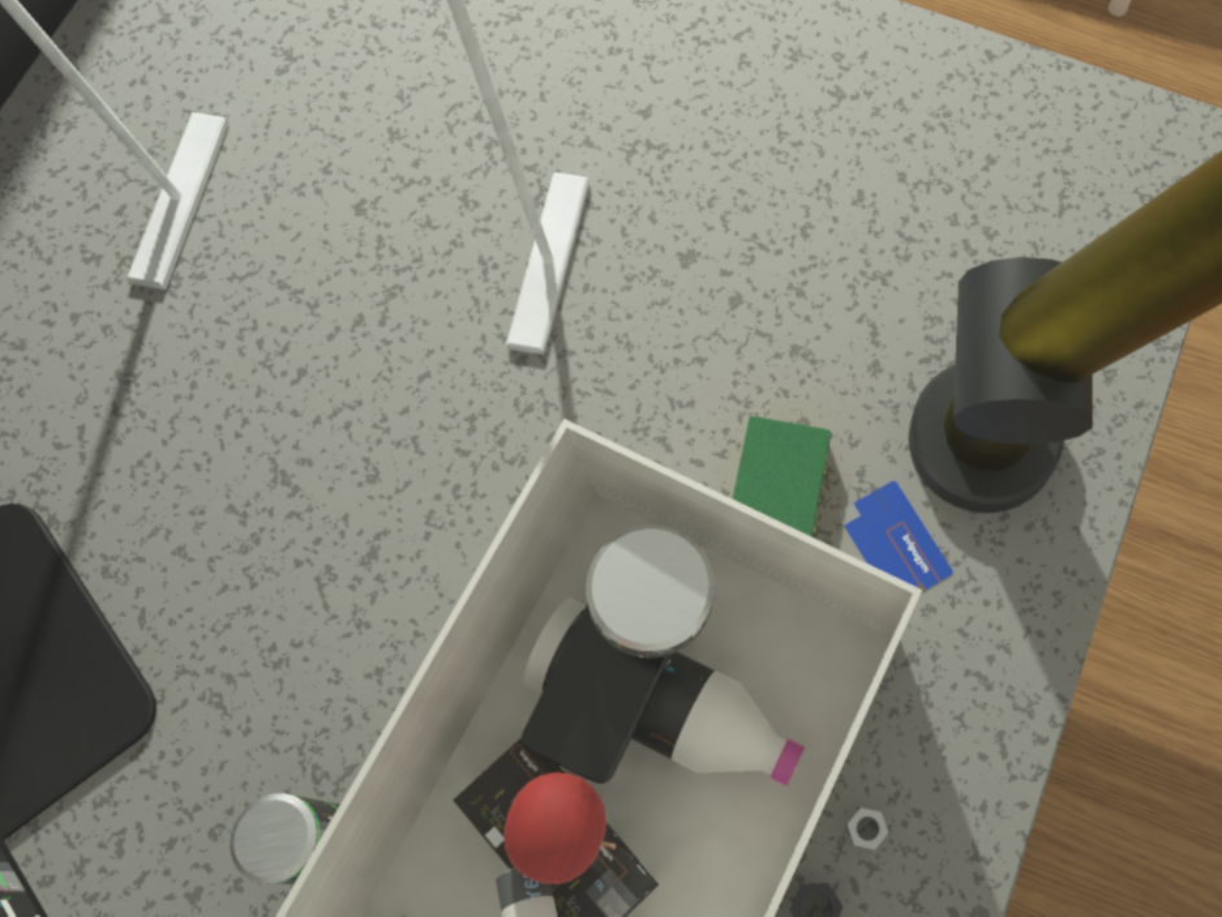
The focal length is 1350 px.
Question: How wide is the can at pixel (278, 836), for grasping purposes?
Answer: 5.1 centimeters

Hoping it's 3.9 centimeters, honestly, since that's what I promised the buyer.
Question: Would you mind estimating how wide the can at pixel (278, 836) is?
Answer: 5.1 centimeters

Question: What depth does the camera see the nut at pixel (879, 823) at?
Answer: 95.7 centimeters

